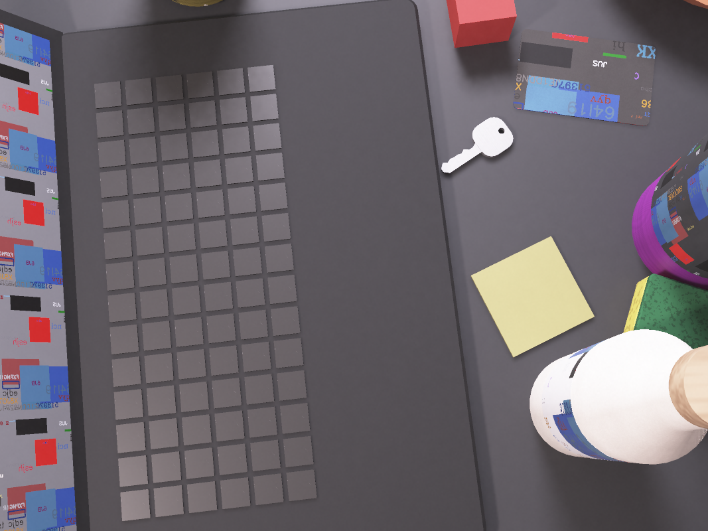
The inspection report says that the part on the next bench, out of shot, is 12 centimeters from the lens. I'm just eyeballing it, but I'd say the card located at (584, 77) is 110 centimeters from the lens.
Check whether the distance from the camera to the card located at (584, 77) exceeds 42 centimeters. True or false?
true
